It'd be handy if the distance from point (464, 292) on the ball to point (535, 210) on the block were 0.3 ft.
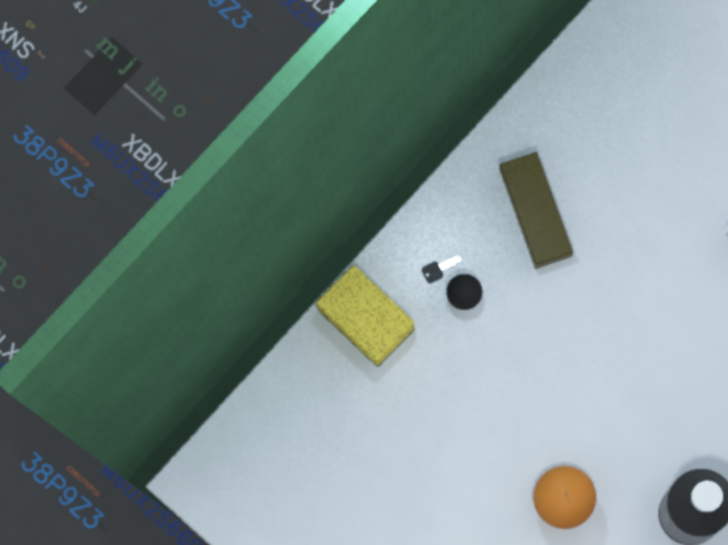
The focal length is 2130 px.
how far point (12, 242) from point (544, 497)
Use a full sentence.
Going straight from point (12, 242) to point (544, 497) covers 4.3 ft.
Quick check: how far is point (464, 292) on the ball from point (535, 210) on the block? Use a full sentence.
Measured point to point, point (464, 292) on the ball and point (535, 210) on the block are 0.4 ft apart.
